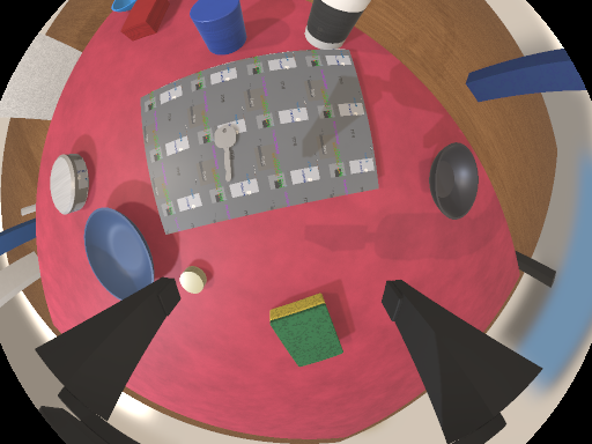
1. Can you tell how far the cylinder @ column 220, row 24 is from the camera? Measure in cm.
10.2 centimeters.
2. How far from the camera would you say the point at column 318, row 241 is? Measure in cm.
22 centimeters.
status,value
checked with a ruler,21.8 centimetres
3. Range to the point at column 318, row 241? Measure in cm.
21.8 centimeters.
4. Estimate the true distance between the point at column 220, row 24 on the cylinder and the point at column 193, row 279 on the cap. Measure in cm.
26 centimeters.
